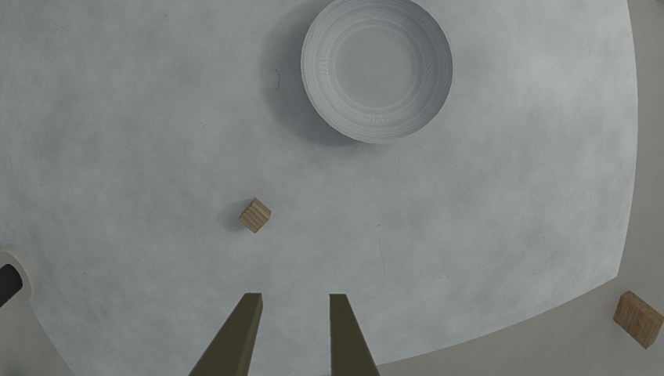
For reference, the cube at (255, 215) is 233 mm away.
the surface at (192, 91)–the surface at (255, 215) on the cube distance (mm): 105
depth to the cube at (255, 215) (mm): 233
